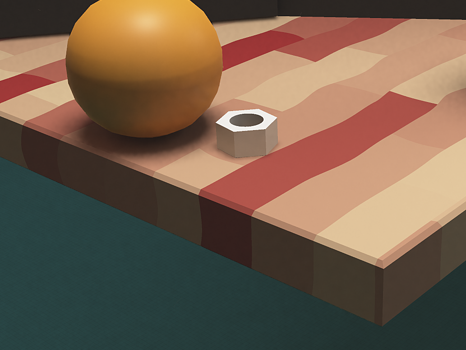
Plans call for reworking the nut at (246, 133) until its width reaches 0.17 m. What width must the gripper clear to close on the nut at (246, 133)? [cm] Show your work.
Distance ~ 44.0 cm
Opposite edges: (216, 135), (277, 131)
Span in pixels = sqrt((277 - 216)**2 + (135 - 131)**2) = 61 px
Focal length ~ 930 px
Physical span = distance * span in pixels / focal length = 44.0 * 61 / 930 = 2.9 cm
